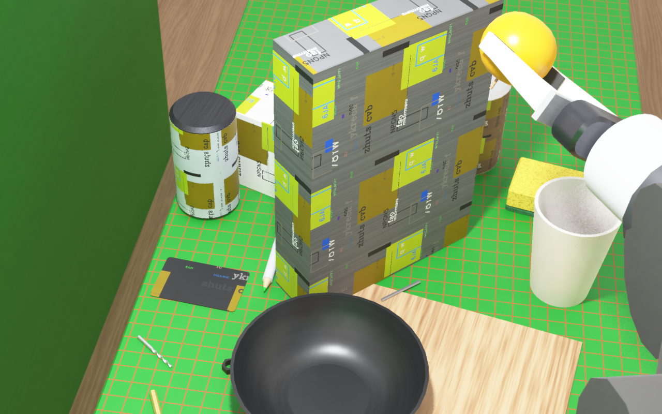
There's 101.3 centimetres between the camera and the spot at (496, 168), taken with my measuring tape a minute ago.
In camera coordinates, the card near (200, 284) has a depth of 89.2 centimetres.
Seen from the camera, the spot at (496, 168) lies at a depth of 101.3 centimetres.
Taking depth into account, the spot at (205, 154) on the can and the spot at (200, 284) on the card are 11 centimetres apart.
